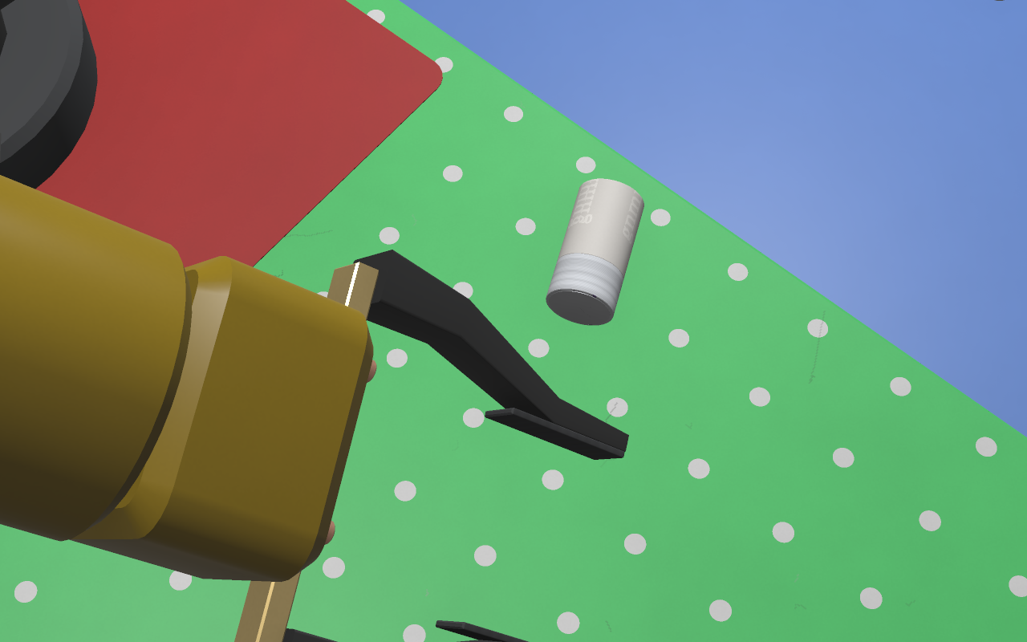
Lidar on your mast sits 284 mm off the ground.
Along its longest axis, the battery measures 56 mm.
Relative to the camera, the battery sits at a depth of 599 mm.
